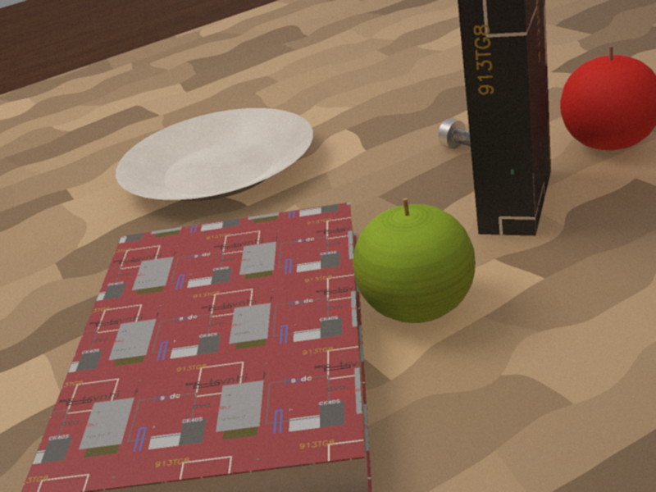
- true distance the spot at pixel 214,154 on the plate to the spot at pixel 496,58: 31.6 centimetres.
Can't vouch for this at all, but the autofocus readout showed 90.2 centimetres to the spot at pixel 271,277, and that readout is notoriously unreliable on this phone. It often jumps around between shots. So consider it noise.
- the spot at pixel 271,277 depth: 52.5 centimetres.
